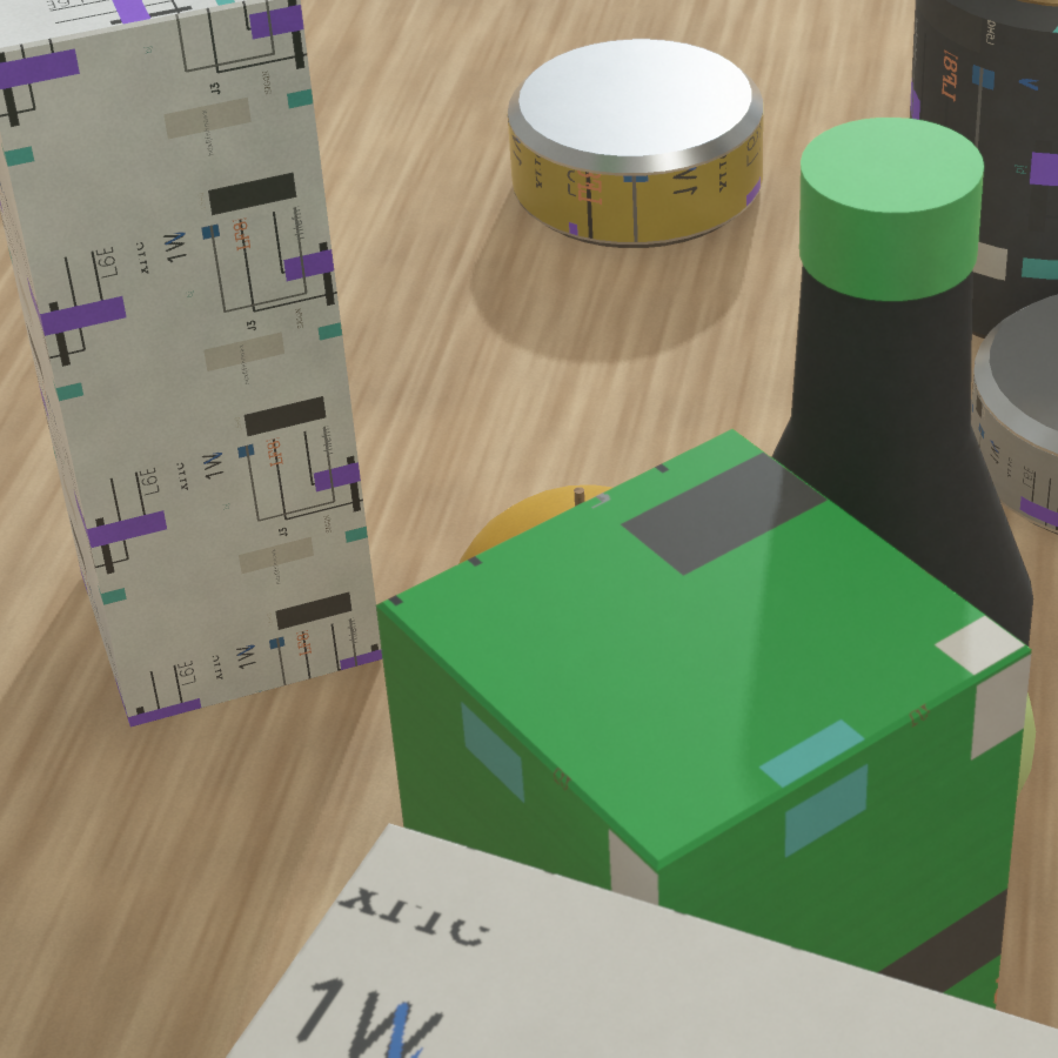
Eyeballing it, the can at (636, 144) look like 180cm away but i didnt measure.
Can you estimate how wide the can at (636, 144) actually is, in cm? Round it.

I'd say 8cm.

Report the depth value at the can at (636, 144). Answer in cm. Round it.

Estimated at 79cm.

